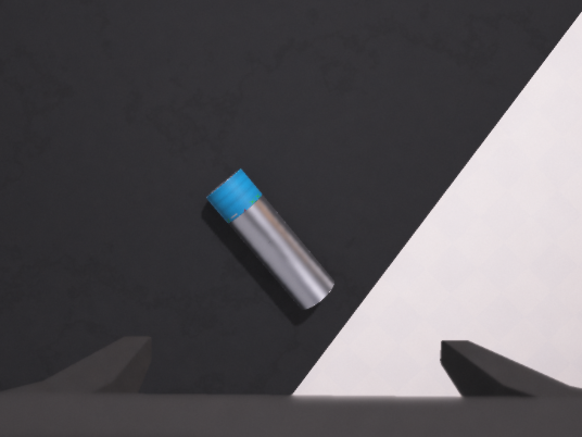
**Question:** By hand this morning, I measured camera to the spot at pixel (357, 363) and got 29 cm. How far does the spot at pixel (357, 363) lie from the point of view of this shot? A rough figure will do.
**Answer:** 29 cm.

